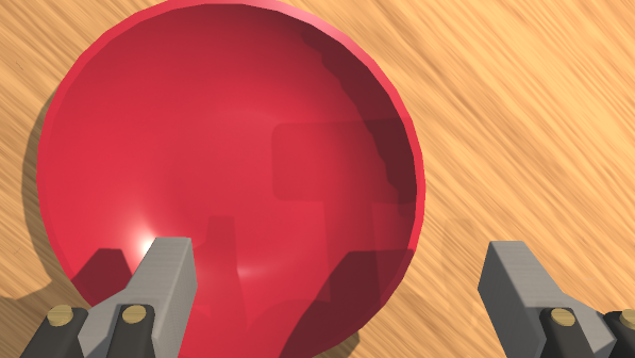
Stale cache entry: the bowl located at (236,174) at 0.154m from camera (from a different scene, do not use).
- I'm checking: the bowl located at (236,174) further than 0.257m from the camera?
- no
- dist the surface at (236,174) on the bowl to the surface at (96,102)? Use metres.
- Roughly 0.056m.
